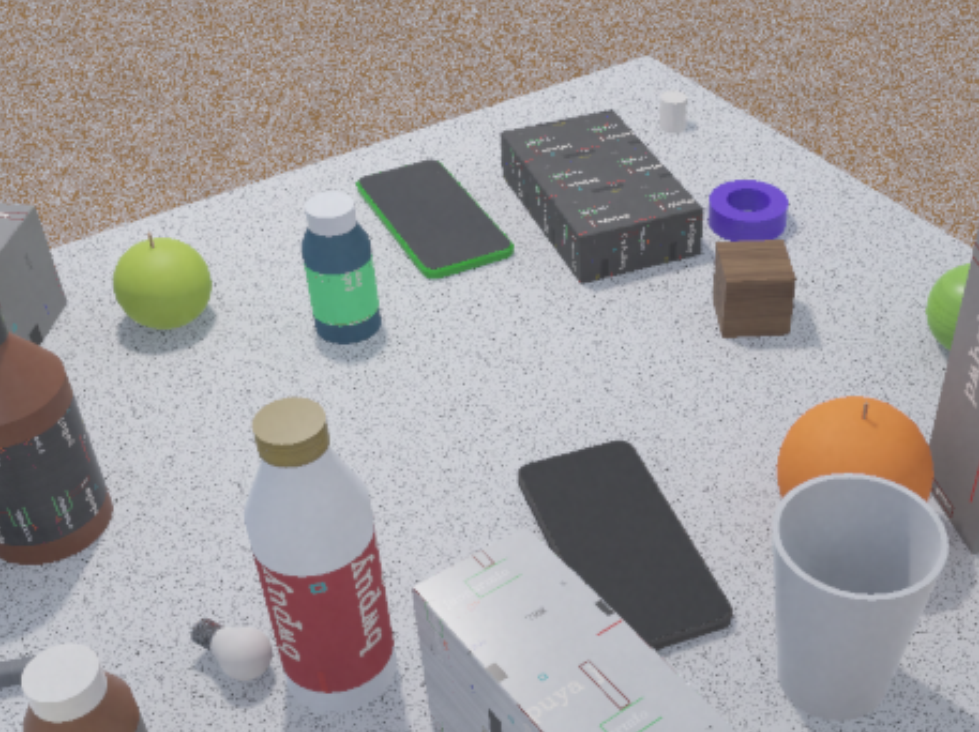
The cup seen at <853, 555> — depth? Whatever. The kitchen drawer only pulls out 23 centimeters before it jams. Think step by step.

Real size ≈ 6.8 cm
Edges: (776, 599), (930, 593)
Size in the image = √((930 - 776)² + (599 - 593)²) = 154 px
Focal length ≈ 1290 px
Distance = focal length × real size / size in the image = 1290 × 6.8 / 154 = 57.0 cm
